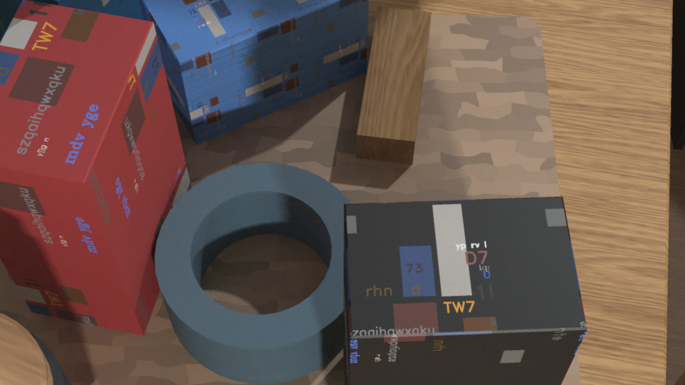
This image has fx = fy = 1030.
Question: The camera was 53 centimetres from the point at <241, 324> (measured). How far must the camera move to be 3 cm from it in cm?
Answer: 50

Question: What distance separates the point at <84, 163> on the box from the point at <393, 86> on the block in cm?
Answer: 24.8

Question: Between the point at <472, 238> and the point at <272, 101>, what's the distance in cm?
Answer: 25.8

